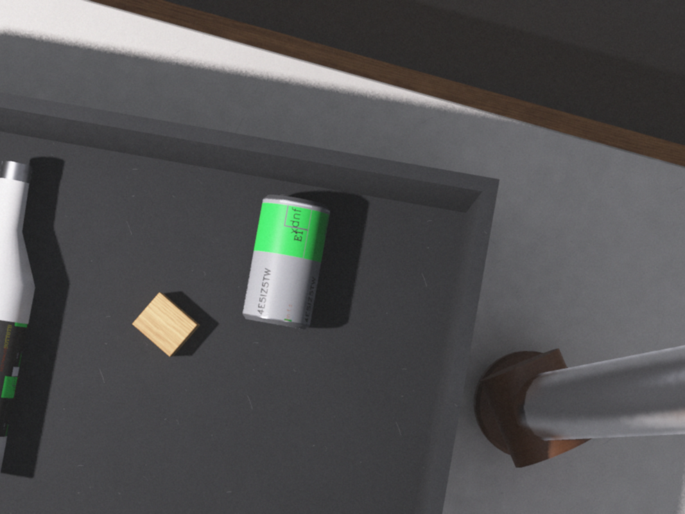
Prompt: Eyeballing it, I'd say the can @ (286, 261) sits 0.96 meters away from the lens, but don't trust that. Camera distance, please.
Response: 1.48 meters

